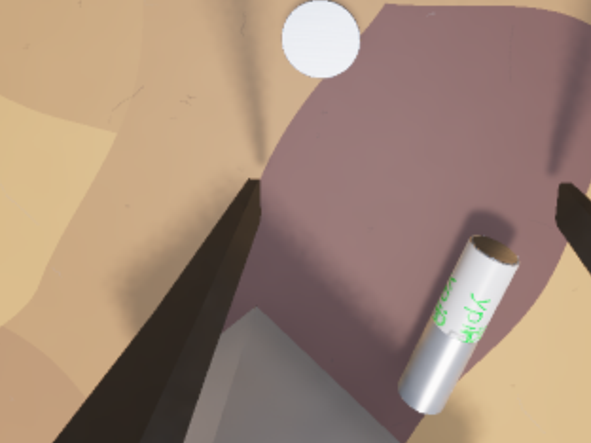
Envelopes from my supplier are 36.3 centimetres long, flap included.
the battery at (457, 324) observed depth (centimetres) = 17.3
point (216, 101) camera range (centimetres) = 16.9
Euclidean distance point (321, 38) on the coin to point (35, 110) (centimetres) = 7.8
